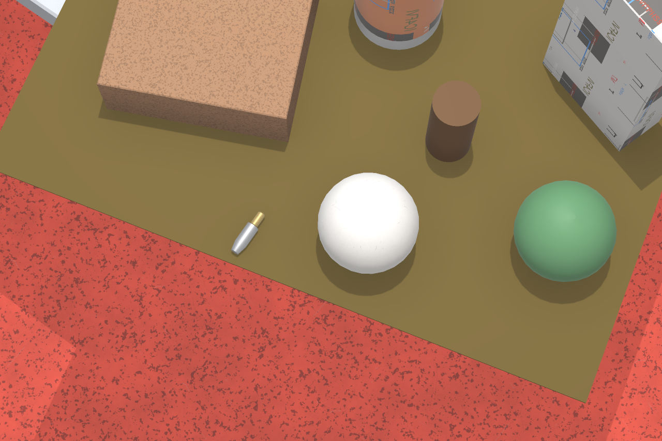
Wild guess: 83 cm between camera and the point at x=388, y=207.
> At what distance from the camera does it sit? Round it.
The camera sees the point at x=388, y=207 at a depth of 94 cm.
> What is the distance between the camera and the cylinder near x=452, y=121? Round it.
The camera sees the cylinder near x=452, y=121 at a depth of 95 cm.
